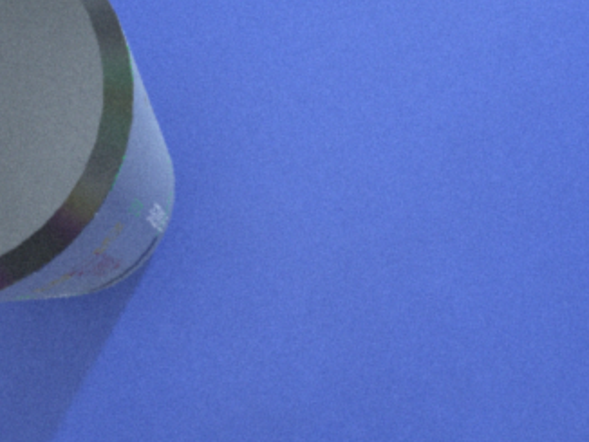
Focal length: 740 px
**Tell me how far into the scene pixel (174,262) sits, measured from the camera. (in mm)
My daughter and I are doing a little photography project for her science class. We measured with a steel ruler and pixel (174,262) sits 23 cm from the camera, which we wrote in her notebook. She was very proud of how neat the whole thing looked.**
230 mm

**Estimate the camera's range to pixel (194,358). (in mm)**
228 mm

